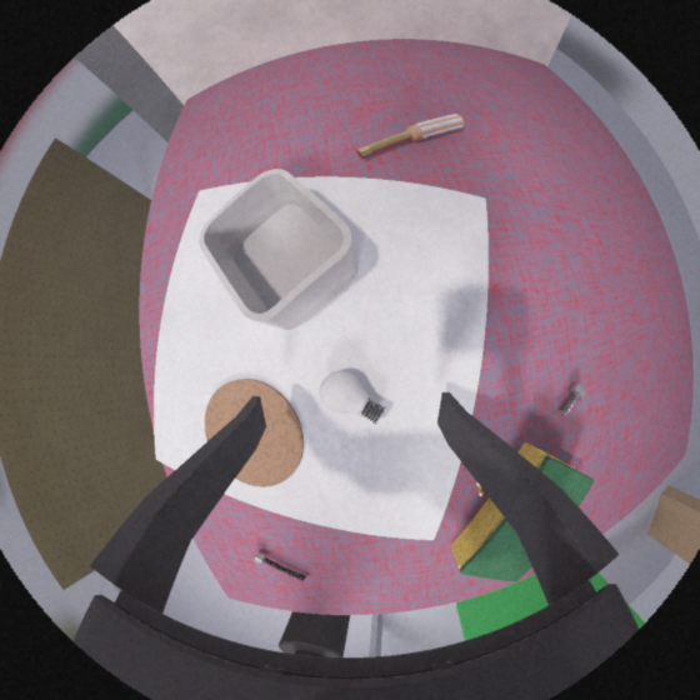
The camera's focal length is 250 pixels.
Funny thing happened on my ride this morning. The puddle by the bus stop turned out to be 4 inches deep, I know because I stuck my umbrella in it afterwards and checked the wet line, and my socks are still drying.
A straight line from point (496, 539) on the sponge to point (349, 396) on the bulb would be 6 inches long.
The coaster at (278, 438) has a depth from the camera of 7 inches.
